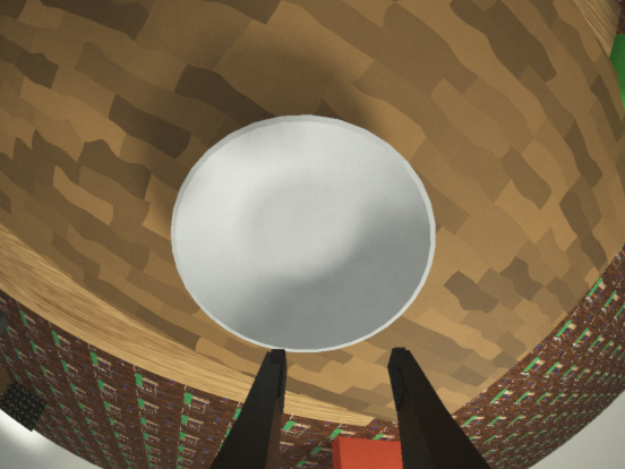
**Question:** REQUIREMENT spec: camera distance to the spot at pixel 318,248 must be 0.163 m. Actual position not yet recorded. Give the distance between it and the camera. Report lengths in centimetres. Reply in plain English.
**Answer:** That's 19cm.

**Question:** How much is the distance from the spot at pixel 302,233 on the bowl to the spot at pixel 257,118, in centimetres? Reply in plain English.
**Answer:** I'd say 7.6cm.

